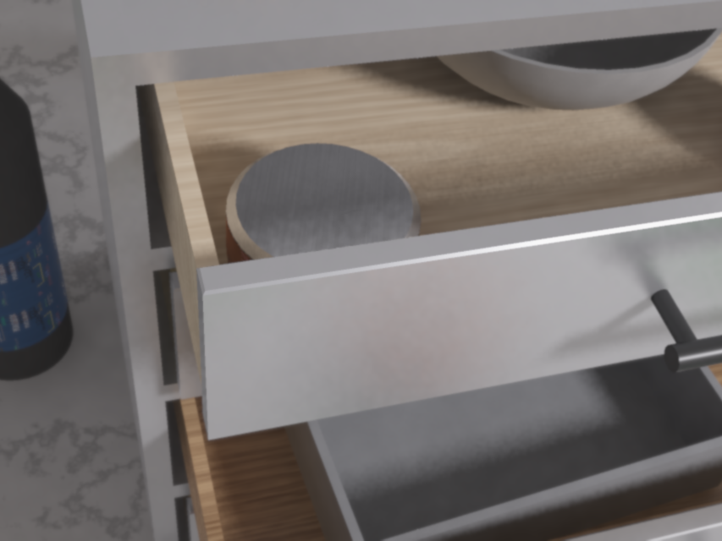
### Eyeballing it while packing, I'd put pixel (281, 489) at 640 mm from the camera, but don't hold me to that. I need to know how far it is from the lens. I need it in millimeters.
around 633 mm

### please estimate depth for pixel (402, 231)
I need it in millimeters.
around 435 mm

